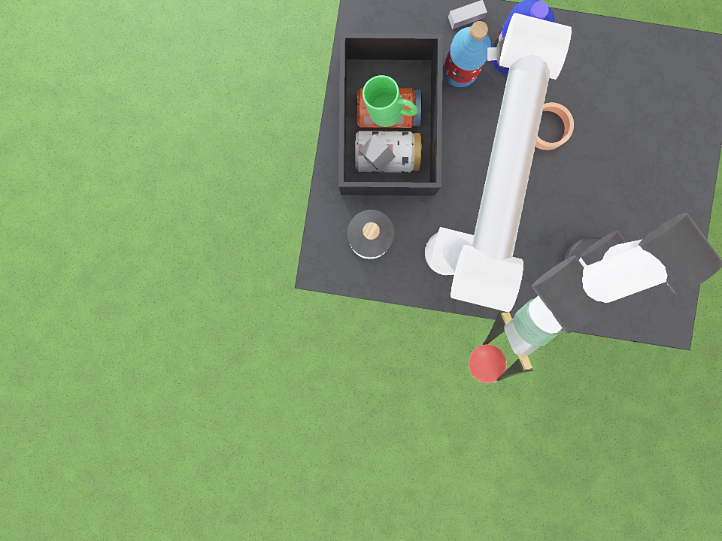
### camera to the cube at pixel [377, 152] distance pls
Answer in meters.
1.72m.

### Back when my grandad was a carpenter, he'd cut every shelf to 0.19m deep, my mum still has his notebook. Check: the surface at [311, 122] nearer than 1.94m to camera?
no

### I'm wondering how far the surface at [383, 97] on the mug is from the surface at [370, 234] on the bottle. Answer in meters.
About 0.37m.

